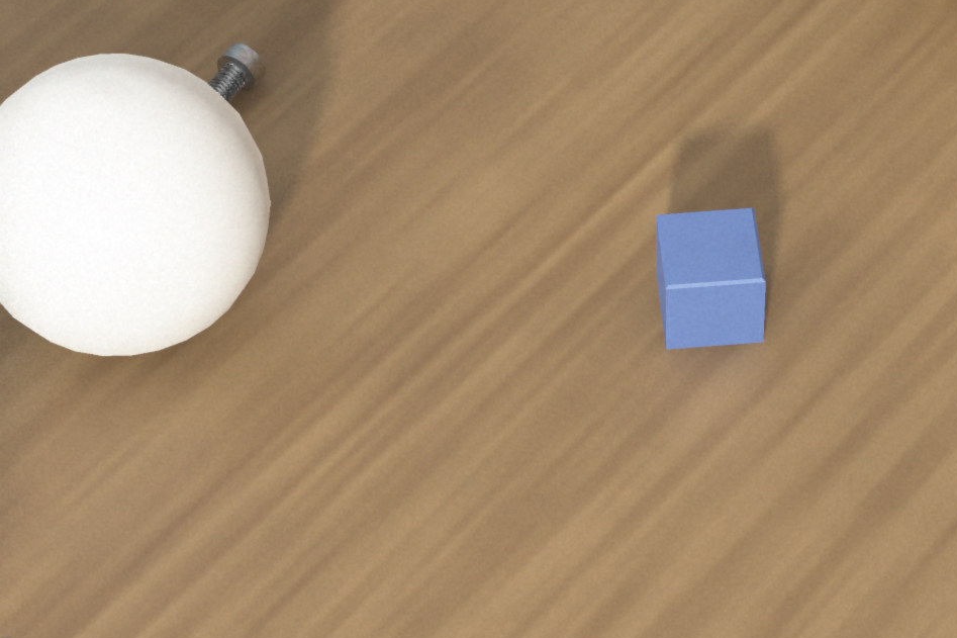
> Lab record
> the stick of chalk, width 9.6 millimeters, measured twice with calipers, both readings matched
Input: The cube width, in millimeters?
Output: 20 millimeters
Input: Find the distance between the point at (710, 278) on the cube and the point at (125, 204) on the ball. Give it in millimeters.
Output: 110 millimeters
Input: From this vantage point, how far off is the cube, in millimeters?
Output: 574 millimeters
